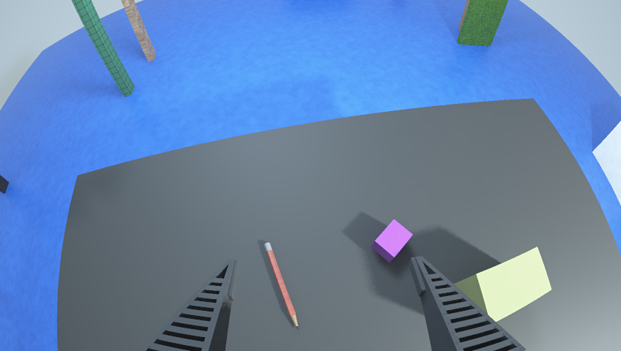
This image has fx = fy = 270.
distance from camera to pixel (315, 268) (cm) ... 33.3
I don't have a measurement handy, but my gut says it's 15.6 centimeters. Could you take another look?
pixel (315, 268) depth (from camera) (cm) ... 33.3
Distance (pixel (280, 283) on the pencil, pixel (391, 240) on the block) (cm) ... 14.6
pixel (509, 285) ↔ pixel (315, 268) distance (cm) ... 23.9
